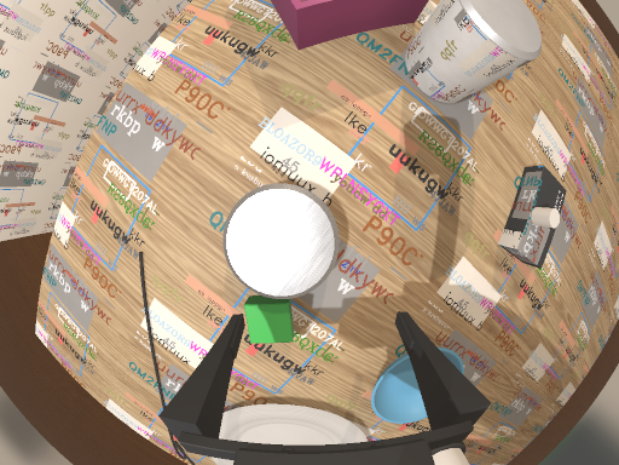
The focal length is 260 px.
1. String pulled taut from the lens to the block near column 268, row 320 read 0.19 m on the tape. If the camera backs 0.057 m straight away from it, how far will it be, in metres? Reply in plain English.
That would be 0.247 m.
